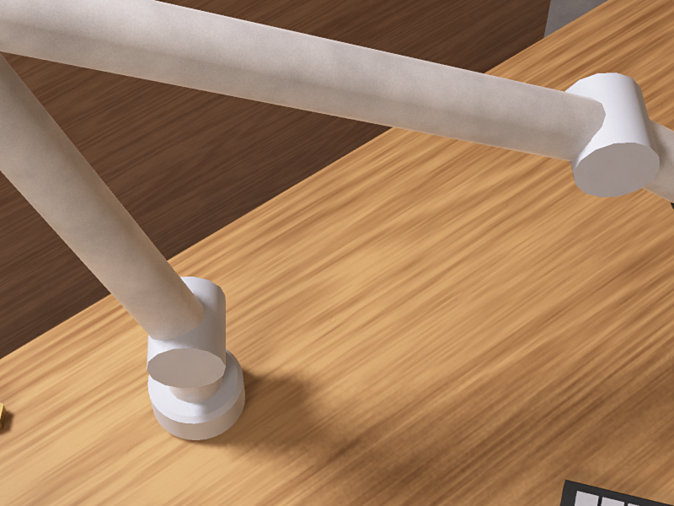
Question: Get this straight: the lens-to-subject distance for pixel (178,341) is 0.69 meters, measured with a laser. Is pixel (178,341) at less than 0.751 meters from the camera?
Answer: Yes.

